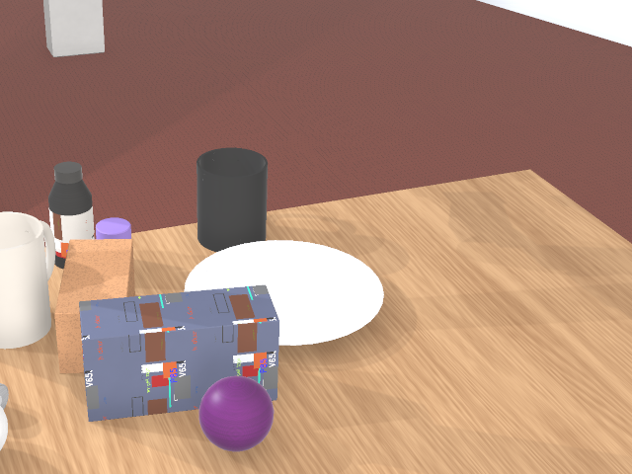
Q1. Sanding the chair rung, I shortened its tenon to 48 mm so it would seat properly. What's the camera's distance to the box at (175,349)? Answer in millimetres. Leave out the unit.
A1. 978

